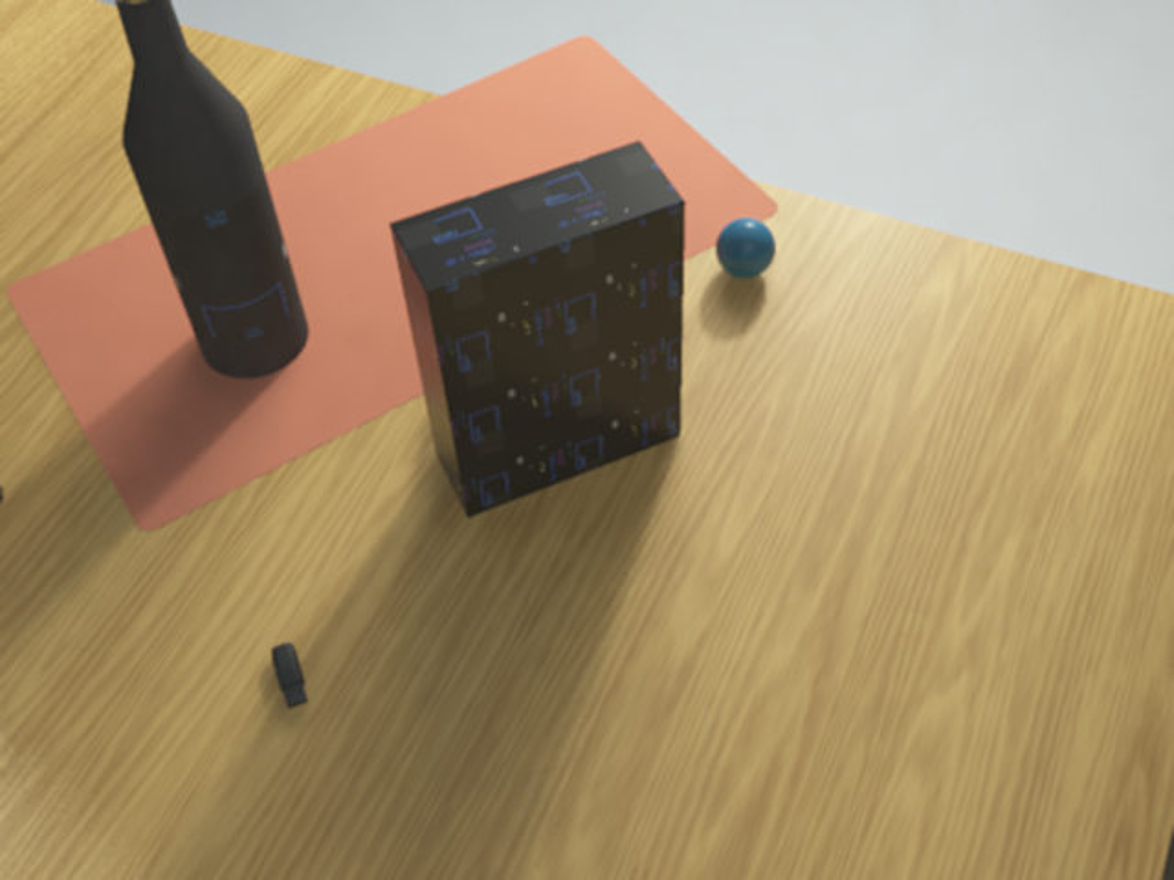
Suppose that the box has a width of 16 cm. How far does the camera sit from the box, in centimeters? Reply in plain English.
The depth is 79.2 cm.
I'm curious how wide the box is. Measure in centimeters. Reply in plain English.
I'll go with the given 16 cm.
